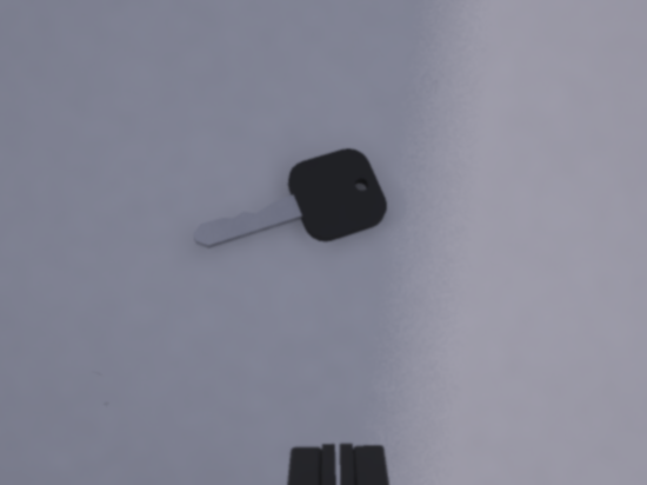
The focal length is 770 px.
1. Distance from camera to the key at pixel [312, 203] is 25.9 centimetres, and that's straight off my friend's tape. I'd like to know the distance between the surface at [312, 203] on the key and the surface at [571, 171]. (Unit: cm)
9.8 centimetres
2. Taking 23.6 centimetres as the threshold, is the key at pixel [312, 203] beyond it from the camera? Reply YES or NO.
YES
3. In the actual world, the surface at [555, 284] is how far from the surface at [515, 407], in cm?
4.6 centimetres
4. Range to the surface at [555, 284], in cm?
26.3 centimetres
